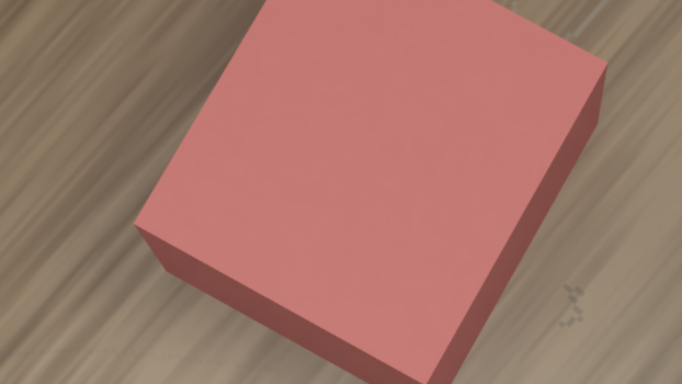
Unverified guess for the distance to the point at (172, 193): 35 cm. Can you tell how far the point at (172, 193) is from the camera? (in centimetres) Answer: 30.8 cm
